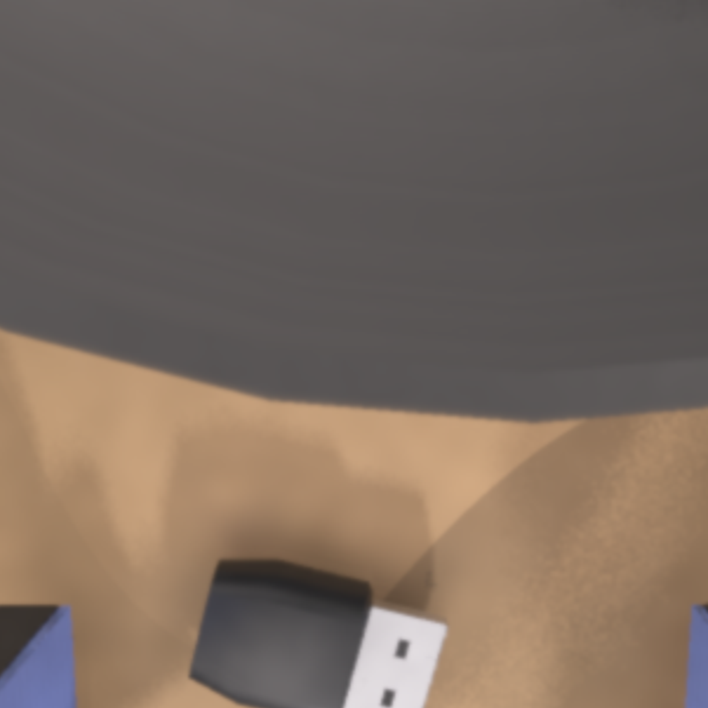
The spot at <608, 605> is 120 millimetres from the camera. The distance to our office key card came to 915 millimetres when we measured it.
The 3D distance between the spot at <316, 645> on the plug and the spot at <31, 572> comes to 33 millimetres.
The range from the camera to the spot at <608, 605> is 120 millimetres.
